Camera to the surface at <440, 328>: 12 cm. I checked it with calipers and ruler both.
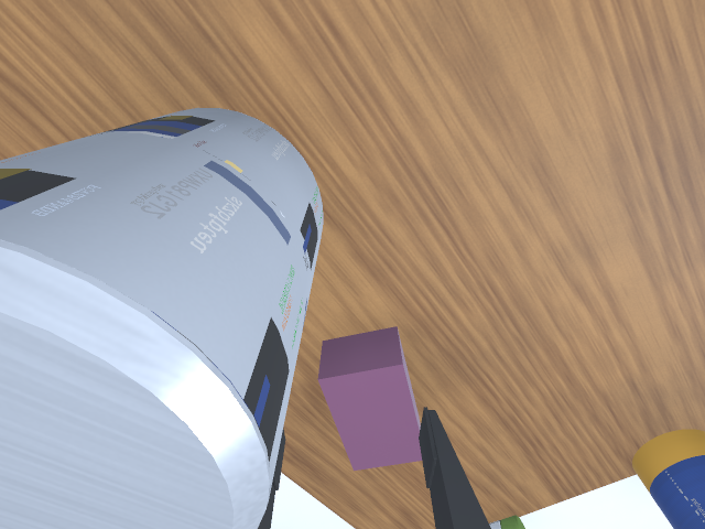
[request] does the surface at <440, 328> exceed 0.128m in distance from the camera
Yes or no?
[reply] no
